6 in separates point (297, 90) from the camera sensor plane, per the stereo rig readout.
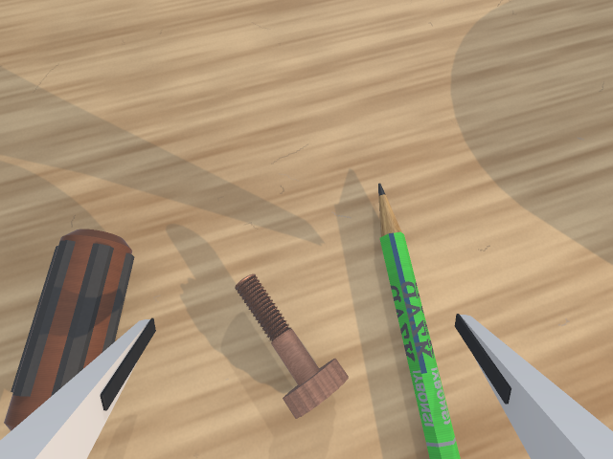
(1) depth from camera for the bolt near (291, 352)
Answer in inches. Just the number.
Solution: 4.2
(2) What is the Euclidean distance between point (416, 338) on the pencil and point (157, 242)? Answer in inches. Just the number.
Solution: 3.5
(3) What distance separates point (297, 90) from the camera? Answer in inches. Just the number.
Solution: 6
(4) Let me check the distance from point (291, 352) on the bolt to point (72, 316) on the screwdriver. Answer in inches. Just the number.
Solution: 2.3
